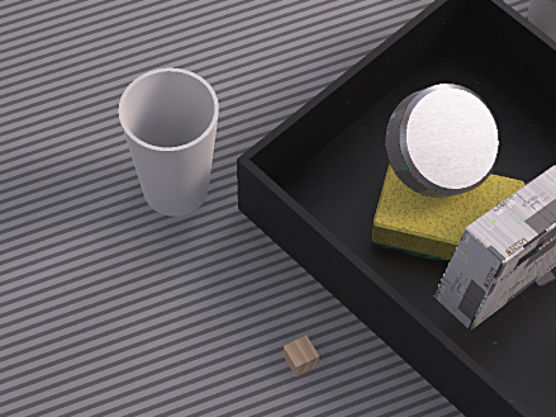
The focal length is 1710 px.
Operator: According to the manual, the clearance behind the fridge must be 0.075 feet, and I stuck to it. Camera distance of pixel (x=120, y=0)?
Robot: That's 4.8 feet.
